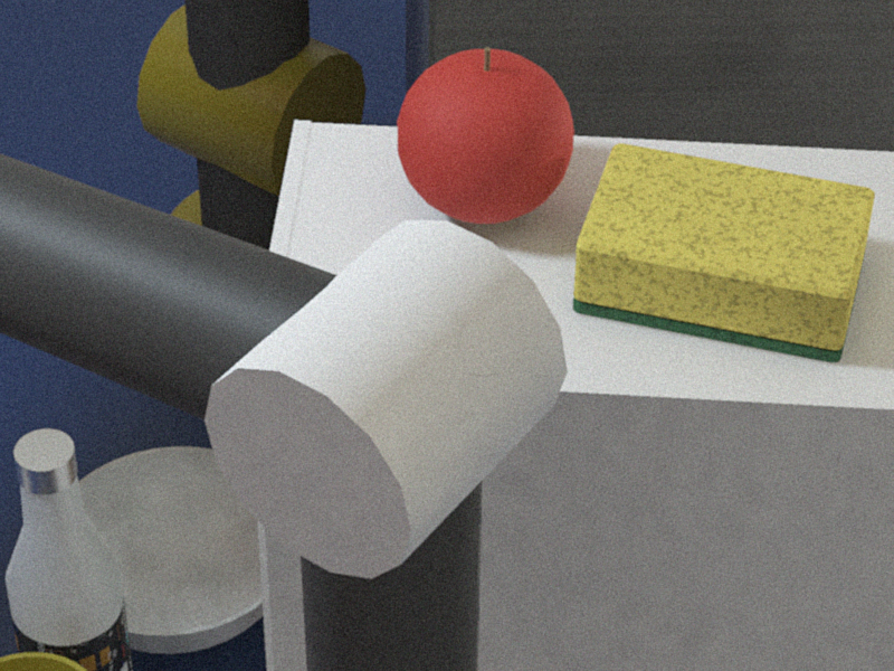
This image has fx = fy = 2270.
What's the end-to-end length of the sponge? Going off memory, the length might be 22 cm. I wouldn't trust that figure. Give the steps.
Depth ≈ 89.6 cm
Opposite edges: (584, 223), (858, 276)
Size in the image = √((858 − 584)² + (276 − 223)²) = 279 px
Real size = depth × size in the image ÷ focal length = 89.6 × 279 ÷ 2270 = 11.0 cm
